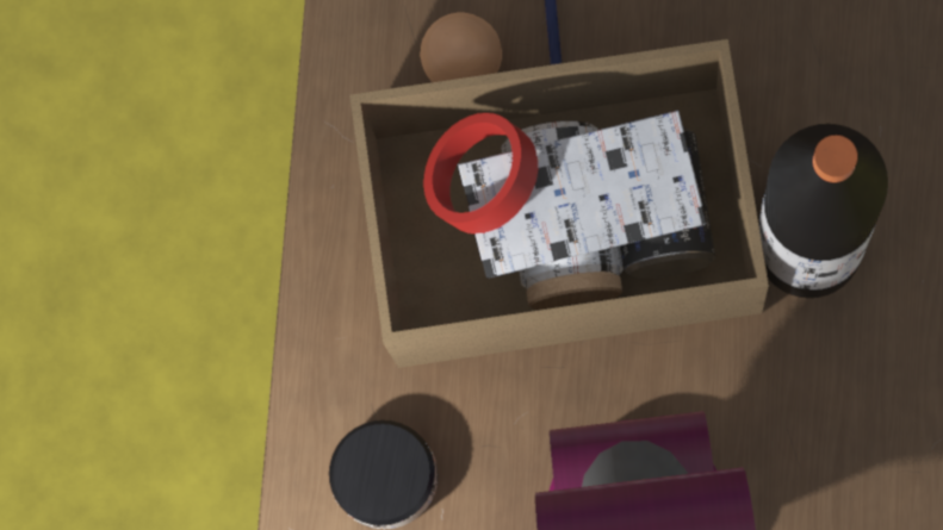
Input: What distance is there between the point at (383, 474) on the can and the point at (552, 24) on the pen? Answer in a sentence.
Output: As the crow flies, the point at (383, 474) on the can to the point at (552, 24) on the pen is 0.4 m.
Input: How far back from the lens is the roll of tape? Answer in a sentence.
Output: Measured from the camera, the roll of tape is 2.02 m away.
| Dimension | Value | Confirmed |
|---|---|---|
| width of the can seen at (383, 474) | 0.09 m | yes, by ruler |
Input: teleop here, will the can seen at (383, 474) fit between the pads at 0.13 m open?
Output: Yep
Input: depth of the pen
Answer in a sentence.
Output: Seen from the camera, the pen lies at a depth of 2.24 m.
